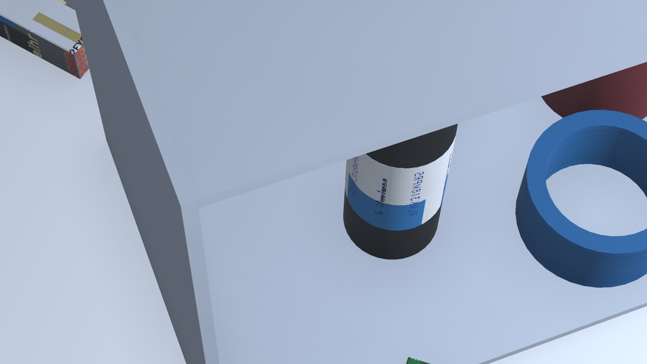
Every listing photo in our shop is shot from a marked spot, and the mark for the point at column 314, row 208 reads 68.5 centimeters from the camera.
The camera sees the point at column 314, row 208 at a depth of 68.5 centimeters.
